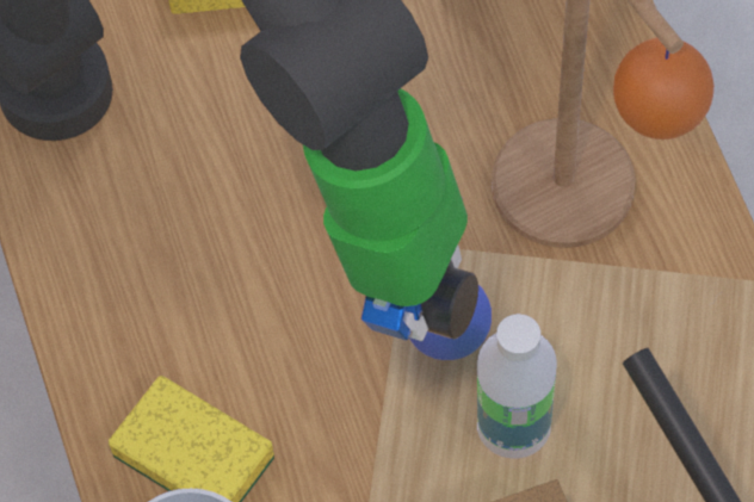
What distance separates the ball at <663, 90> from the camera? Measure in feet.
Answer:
Estimated at 4.8 ft.
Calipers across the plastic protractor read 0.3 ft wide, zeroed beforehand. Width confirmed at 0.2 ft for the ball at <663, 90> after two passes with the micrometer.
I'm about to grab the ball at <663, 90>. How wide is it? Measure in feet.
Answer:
0.2 ft, as you mentioned.
